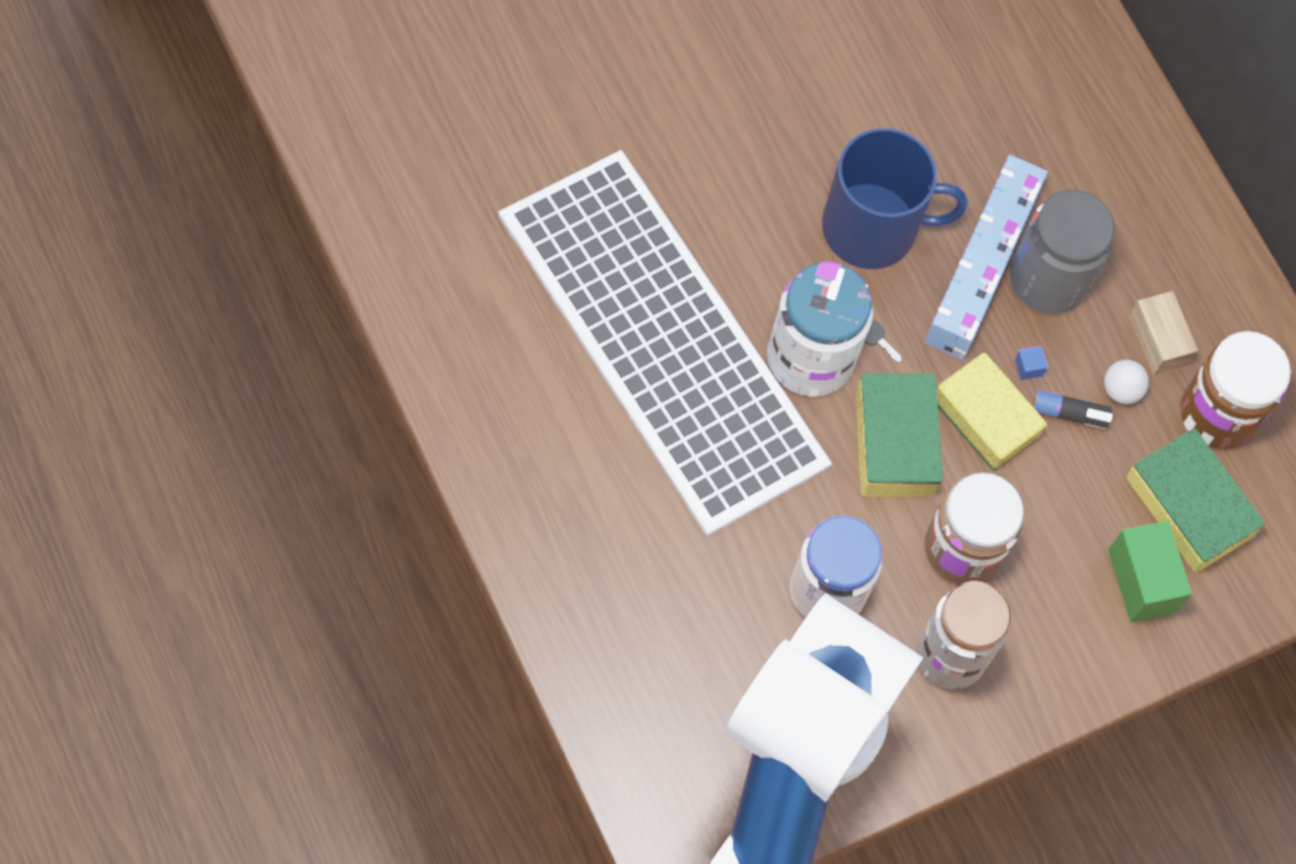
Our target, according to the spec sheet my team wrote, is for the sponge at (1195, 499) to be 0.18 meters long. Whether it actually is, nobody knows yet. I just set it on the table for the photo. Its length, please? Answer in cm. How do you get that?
Distance from the camera ≈ 229.0 cm
Endpoints: (1158, 448), (1231, 549)
Span in the image = √((1231 - 1158)² + (549 - 448)²) = 125 px
Focal length ≈ 2570 px
Physical span = distance from the camera × span in the image / focal length = 229.0 × 125 / 2570 = 11.1 cm
